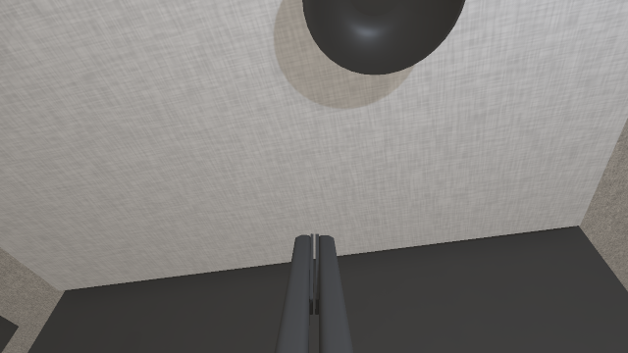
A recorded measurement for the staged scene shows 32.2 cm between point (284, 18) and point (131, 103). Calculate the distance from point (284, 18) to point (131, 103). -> 32.2 cm.
